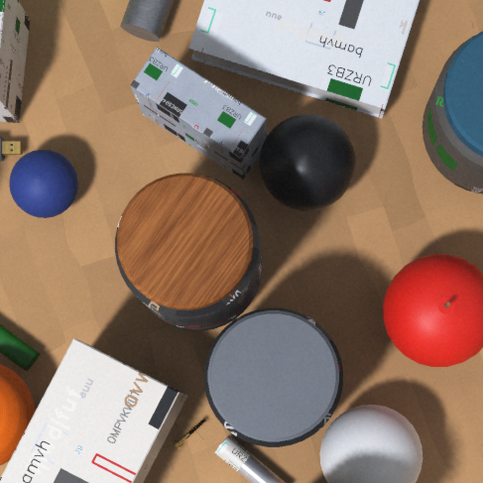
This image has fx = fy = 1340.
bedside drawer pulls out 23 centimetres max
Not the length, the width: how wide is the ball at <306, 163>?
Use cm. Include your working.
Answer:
Distance from the camera ≈ 81.7 cm
Edge pixels: (260, 162), (354, 162)
Span in the image = 354 − 260 = 94 px
Real span = distance from the camera × span in the image / focal length = 81.7 × 94 / 1340 = 5.7 cm
